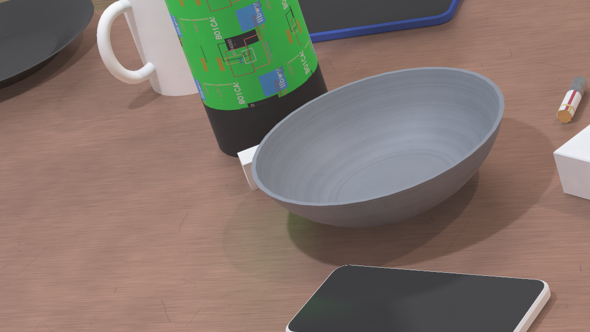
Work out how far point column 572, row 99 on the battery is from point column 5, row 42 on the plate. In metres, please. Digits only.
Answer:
0.615
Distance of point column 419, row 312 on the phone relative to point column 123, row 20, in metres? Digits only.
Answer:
0.633
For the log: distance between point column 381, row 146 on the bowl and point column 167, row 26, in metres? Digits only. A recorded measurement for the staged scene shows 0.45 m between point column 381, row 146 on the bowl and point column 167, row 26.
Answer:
0.45
